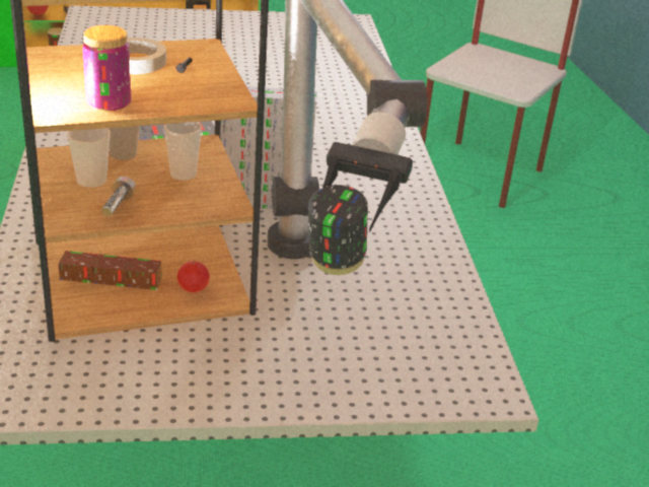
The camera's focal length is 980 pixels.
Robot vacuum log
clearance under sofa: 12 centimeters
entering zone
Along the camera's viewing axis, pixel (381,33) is 534 centimeters out.
